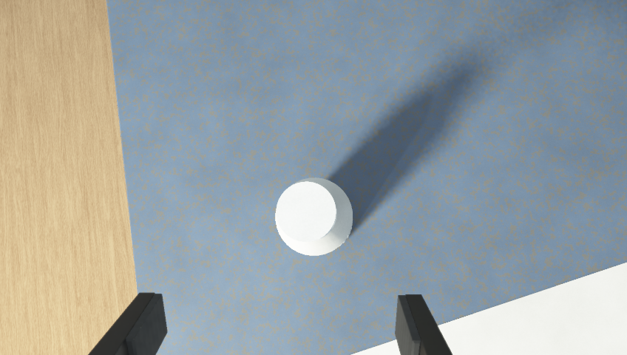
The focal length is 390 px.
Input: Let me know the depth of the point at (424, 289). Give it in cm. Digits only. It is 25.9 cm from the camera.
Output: 25.9
